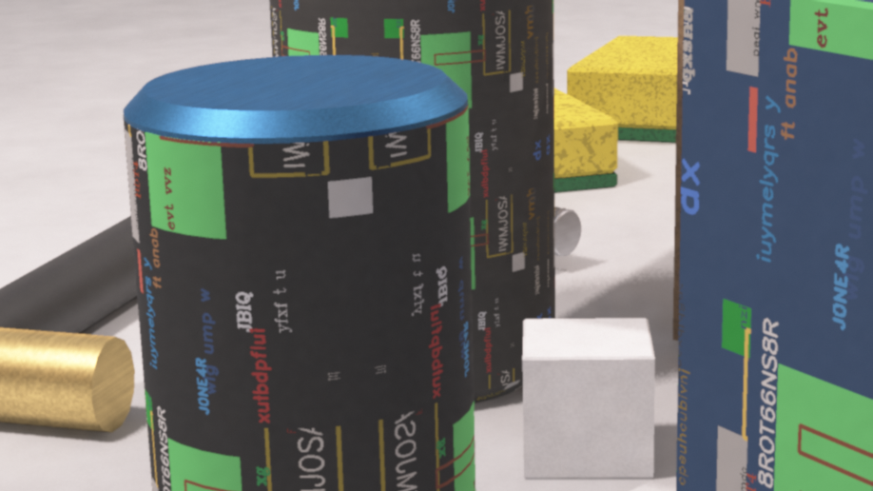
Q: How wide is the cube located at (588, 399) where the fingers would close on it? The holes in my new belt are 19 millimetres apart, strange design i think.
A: It measures about 33 millimetres.
